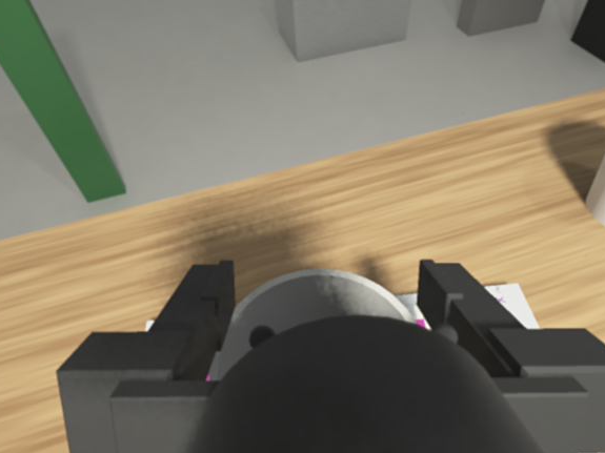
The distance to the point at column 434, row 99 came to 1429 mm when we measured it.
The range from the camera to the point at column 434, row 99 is 1429 mm.
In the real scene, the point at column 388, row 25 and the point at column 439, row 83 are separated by 340 mm, point to point.
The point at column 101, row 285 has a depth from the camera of 209 mm.
